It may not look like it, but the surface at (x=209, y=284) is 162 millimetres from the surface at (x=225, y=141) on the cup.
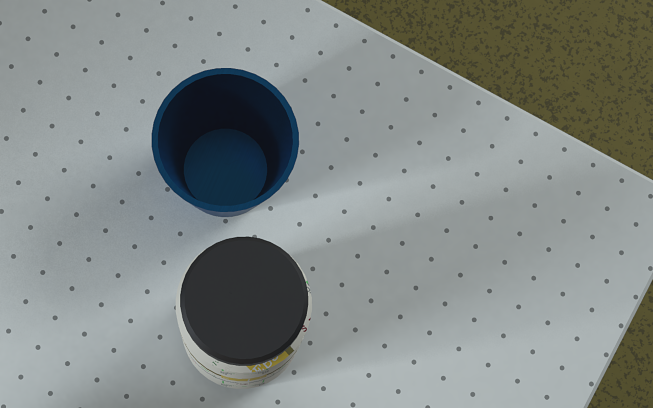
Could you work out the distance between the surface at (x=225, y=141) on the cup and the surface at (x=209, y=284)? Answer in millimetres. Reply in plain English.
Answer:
Based on your figure, 162 millimetres.
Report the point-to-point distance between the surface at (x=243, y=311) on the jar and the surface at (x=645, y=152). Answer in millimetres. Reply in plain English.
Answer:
I get 857 millimetres.
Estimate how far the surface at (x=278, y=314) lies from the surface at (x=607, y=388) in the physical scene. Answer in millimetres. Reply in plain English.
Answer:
I get 804 millimetres.
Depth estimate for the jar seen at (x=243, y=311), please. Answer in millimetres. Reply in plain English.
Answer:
That's 732 millimetres.
